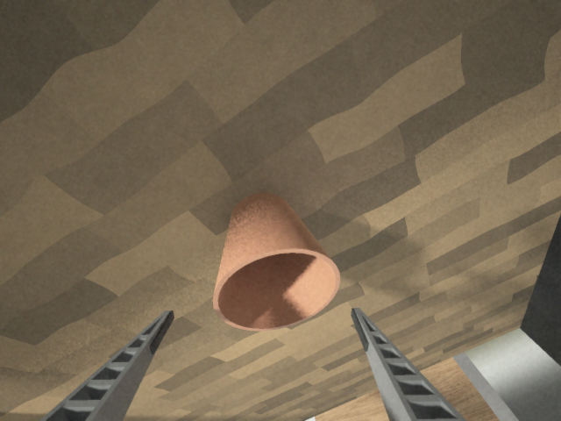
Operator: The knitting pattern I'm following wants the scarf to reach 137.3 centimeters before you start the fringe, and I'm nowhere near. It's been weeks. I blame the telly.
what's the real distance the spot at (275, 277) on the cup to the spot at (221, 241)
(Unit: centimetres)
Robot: 6.3
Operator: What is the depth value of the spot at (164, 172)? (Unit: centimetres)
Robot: 16.8
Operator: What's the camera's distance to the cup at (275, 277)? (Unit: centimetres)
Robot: 19.6
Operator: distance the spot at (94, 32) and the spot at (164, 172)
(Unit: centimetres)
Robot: 8.2
